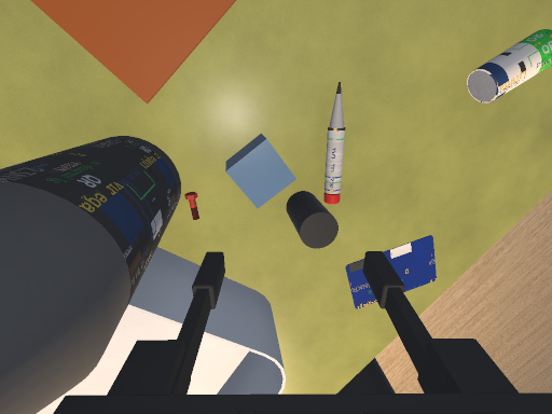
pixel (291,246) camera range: 23.4cm
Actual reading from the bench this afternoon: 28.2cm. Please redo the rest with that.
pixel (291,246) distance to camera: 28.2cm
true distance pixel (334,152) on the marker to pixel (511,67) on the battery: 15.4cm
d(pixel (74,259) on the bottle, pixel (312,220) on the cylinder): 15.6cm
